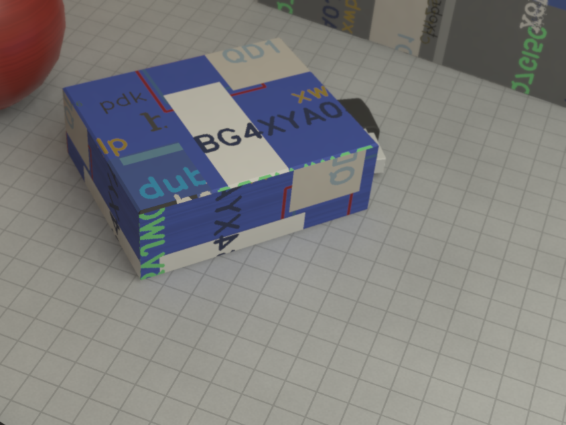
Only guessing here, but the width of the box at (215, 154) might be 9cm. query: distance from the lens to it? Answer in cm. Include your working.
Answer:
Physical span: about 9.0 cm
Opposite edges: (88, 188), (343, 108)
Span in pixels = sqrt((343 - 88)^2 + (188 - 108)^2) = 267 px
Focal length: about 1010 px
Distance = focal length * physical span / span in pixels = 1010 * 9.0 / 267 = 34.0 cm
